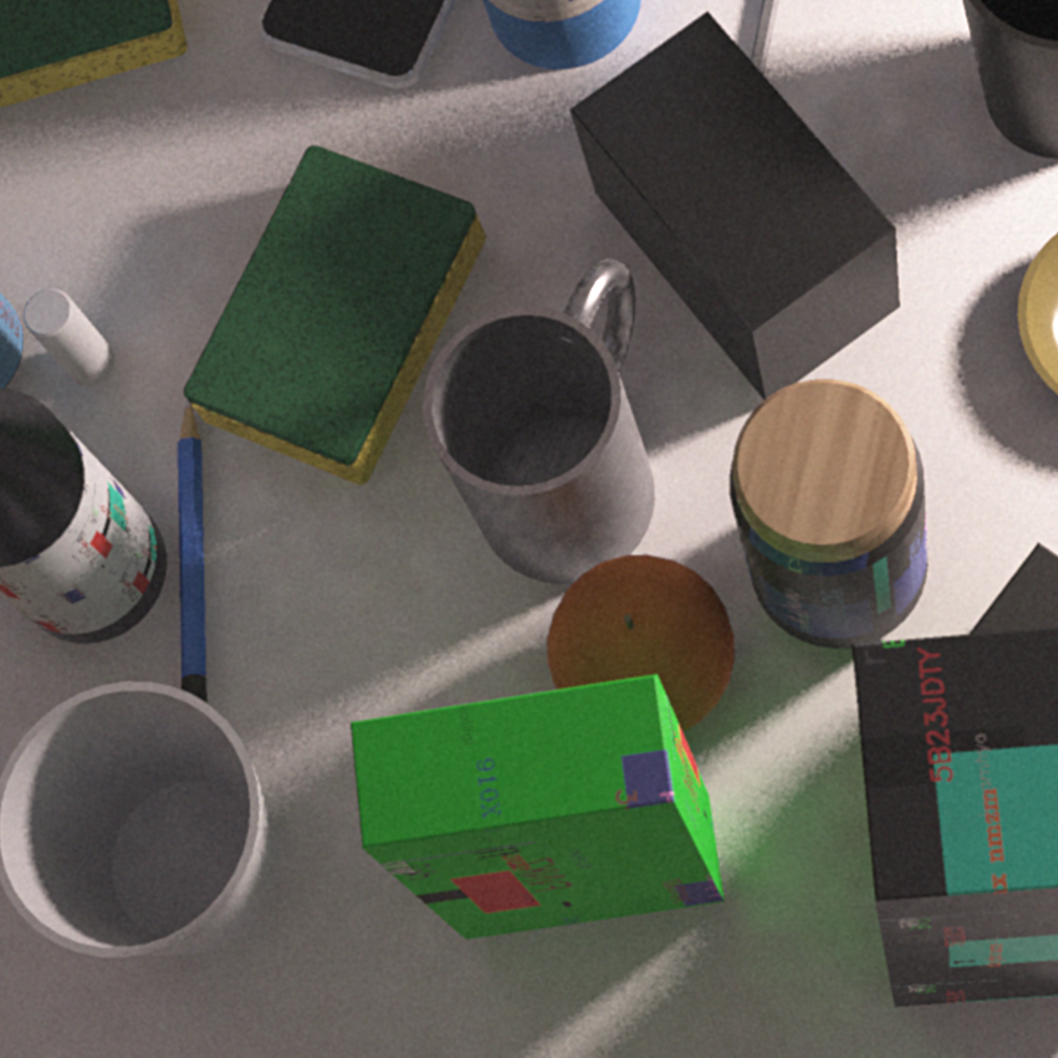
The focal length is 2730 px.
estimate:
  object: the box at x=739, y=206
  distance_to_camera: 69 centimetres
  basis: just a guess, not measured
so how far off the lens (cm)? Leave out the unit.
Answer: 93.2
